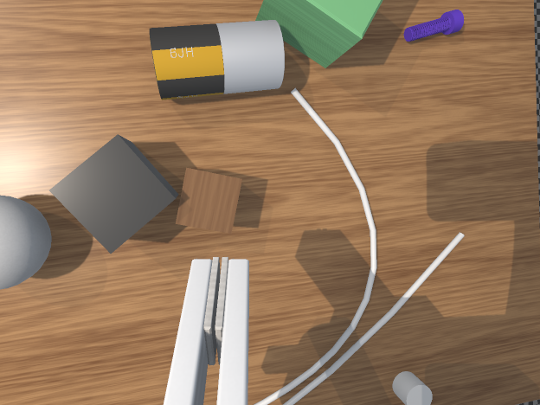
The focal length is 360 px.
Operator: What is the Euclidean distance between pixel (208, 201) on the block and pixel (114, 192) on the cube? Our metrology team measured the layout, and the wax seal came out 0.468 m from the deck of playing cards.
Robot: 0.043 m.
